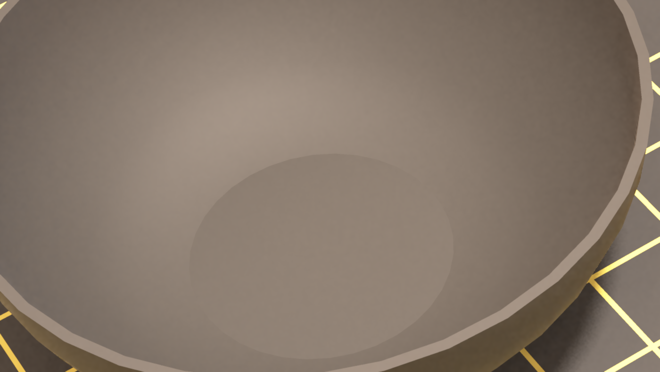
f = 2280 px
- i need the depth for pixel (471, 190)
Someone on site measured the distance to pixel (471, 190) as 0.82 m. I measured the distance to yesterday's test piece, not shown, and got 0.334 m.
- 0.82 m
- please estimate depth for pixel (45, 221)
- 0.798 m
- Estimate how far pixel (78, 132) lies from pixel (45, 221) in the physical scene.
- 0.042 m
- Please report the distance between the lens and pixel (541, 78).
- 0.814 m
